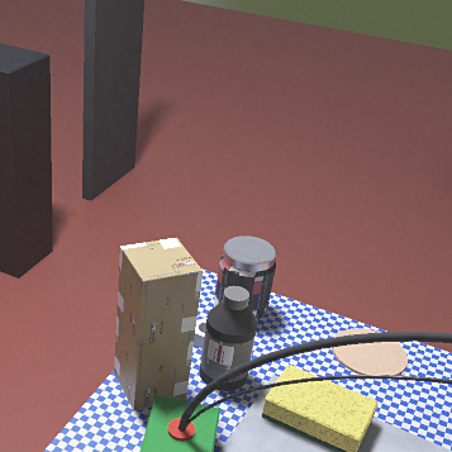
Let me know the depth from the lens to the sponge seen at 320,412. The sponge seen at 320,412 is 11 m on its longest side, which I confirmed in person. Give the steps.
11 m can't be right, so I'll go by the picture.
Real span ≈ 11.1 cm
Opposite edges: (273, 388), (366, 430)
Span in the image = sqrt((366 - 273)^2 + (430 - 388)^2) = 102 px
Focal length ≈ 710 px
Depth = focal length * real span / span in the image = 710 * 11.1 / 102 = 77.3 cm
